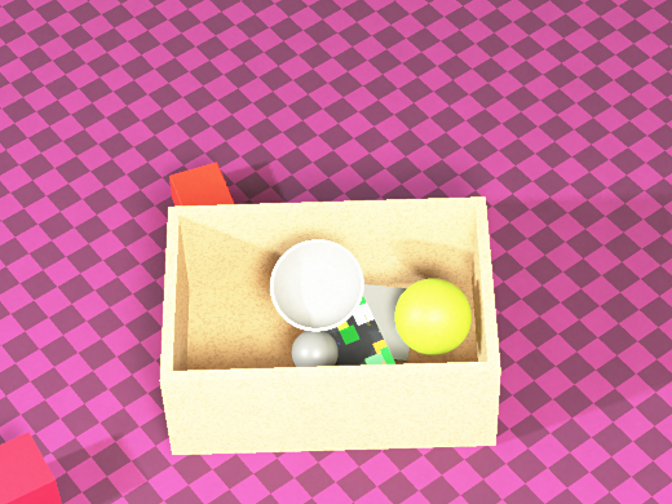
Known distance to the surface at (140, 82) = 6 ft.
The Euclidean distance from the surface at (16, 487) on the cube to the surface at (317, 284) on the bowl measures 1 ft.
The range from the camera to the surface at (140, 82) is 6 ft.
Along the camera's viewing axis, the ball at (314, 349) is 5 ft out.
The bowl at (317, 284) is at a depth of 5 ft.
